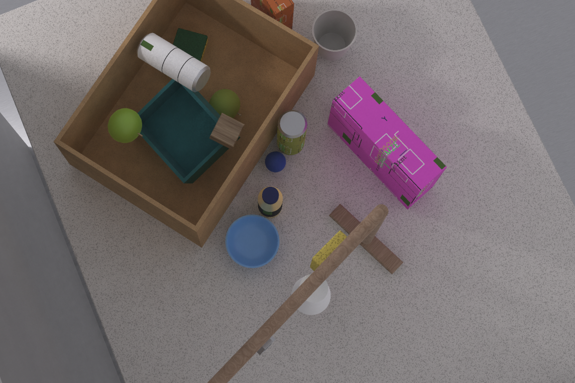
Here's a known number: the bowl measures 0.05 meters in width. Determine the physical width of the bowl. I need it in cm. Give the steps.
True size = 5.0 cm (given)
Answer: 5.0 cm
